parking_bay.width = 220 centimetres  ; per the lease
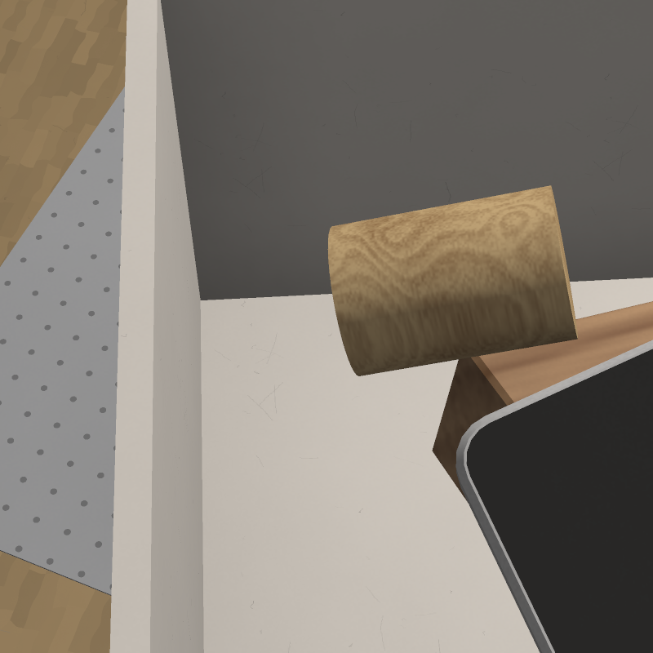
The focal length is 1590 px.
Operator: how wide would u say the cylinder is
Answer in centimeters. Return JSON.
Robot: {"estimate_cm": 3}
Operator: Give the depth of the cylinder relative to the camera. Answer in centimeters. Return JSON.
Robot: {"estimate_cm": 30.7}
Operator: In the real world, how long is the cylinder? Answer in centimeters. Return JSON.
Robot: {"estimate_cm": 4.5}
